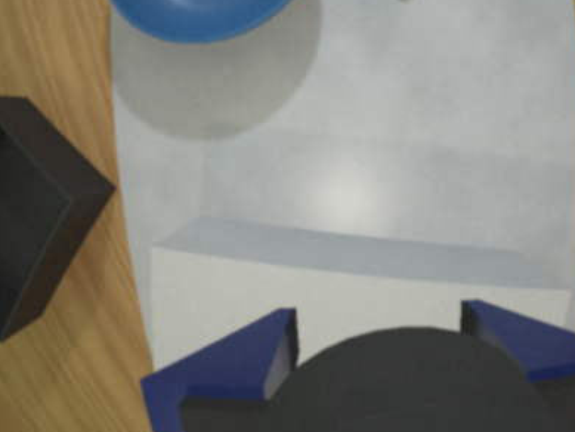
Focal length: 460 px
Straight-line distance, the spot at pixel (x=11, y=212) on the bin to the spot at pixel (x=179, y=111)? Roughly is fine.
About 17 centimetres
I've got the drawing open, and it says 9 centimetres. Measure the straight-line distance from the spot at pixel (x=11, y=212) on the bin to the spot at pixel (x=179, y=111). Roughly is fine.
9 centimetres
